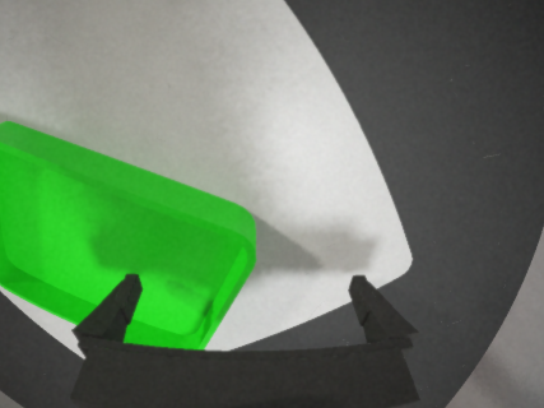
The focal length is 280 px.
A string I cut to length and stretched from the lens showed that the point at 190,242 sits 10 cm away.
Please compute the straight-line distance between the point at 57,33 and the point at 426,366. 29 cm
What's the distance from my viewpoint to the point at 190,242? 10 cm
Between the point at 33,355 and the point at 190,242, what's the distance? 21.3 cm
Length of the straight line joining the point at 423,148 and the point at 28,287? 18.6 cm
